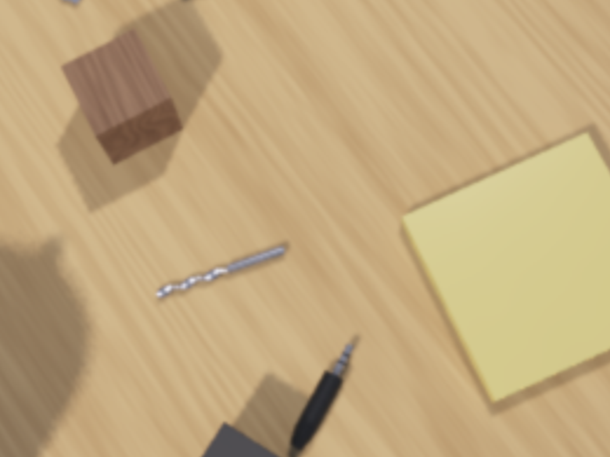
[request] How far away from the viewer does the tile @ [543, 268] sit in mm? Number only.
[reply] 389
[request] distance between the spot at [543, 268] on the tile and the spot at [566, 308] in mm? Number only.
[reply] 18
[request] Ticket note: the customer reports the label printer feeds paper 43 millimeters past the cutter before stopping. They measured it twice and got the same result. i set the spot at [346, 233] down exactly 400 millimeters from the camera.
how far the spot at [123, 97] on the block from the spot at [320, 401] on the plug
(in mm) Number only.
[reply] 142
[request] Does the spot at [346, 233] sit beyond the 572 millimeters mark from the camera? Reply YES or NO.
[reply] NO
